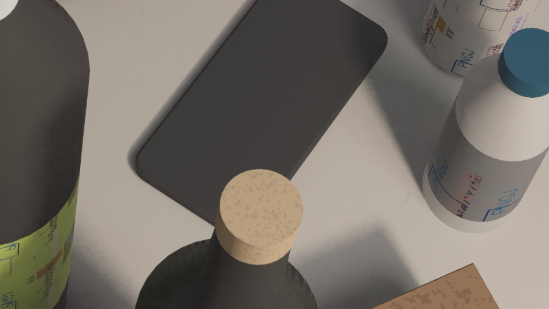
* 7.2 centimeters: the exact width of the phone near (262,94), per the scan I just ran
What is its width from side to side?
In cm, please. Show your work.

Real size ~ 7.2 cm (from the question)
Answer: 7.2 cm
